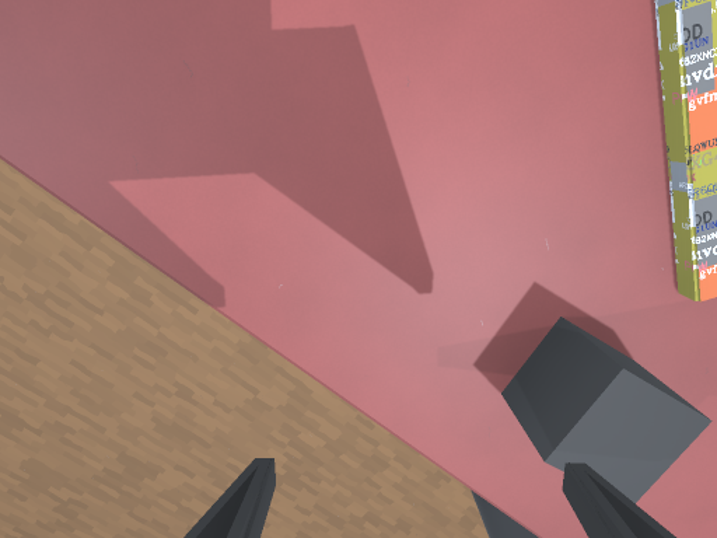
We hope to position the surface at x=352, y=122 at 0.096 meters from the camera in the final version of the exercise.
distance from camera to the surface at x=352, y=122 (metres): 0.14
